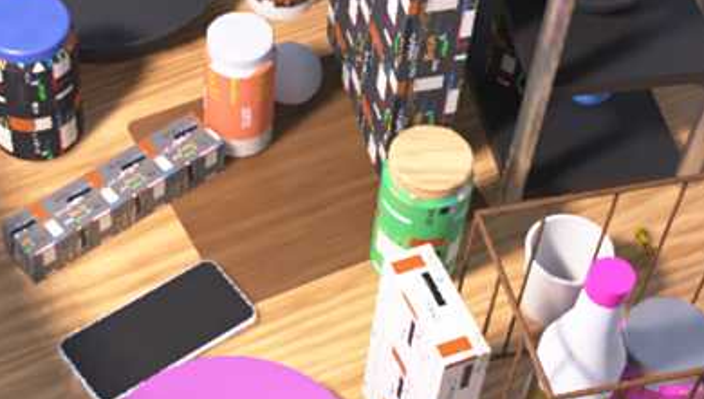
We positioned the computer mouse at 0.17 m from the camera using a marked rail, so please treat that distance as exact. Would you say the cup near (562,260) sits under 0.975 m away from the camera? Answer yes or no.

no

